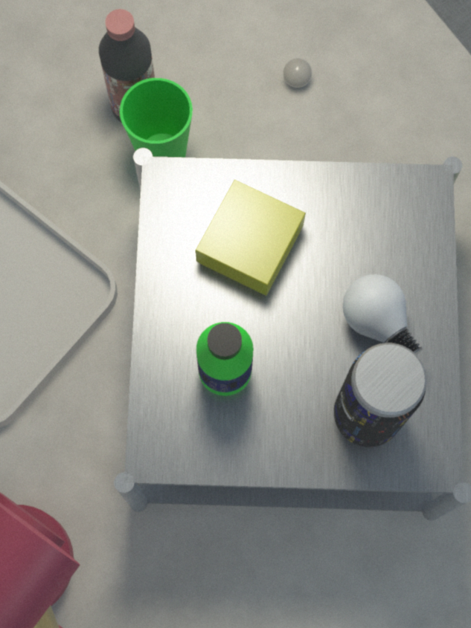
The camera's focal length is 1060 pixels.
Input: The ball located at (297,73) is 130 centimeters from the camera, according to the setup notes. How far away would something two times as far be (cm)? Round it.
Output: 260 centimeters
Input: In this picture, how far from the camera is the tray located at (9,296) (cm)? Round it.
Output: 125 centimeters
